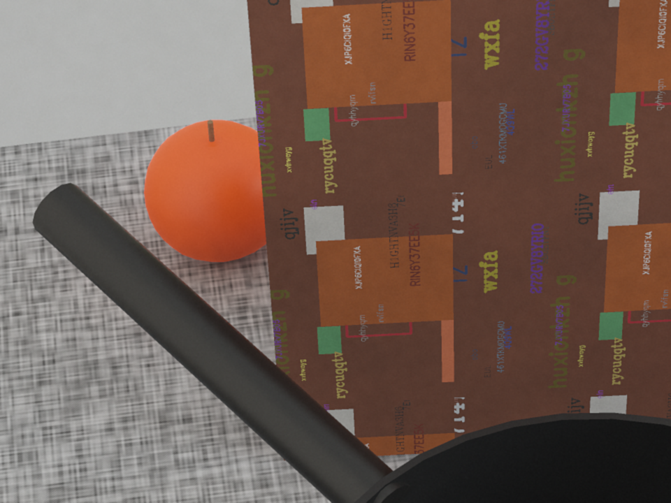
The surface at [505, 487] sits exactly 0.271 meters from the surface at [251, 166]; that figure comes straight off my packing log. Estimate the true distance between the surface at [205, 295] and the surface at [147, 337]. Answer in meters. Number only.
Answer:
0.039
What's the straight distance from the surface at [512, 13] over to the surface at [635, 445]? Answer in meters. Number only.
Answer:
0.175
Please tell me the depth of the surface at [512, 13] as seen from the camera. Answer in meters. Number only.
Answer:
0.944
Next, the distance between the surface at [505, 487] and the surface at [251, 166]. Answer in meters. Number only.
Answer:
0.271
